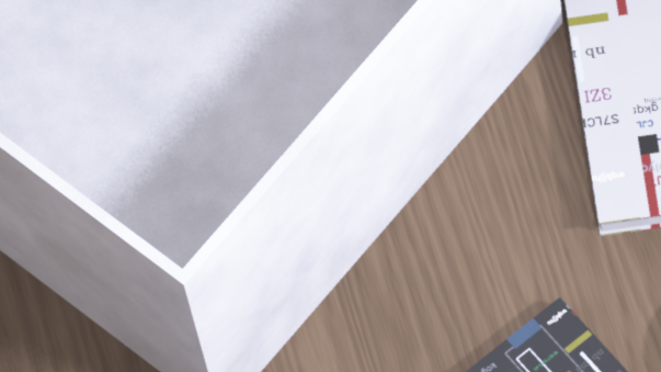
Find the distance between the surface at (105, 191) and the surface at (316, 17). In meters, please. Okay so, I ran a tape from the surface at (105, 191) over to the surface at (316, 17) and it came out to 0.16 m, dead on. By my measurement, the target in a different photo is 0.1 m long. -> 0.16 m
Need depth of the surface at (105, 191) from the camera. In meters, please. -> 3.19 m
